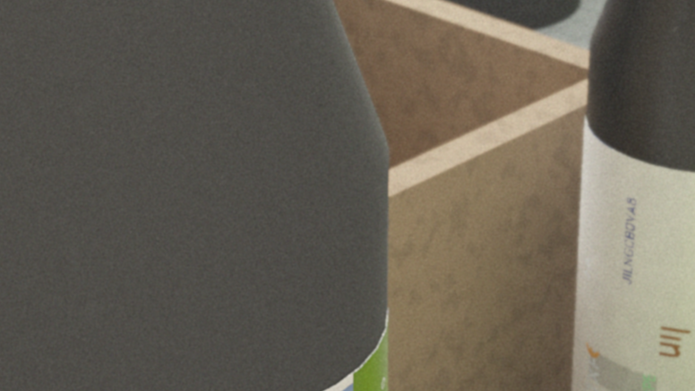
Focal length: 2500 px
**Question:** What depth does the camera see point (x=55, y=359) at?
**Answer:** 29.6 centimeters

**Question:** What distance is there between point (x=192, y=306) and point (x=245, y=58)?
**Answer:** 3 centimeters

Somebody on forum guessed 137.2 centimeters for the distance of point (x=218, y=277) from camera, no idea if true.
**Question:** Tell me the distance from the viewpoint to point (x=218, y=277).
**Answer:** 29.1 centimeters

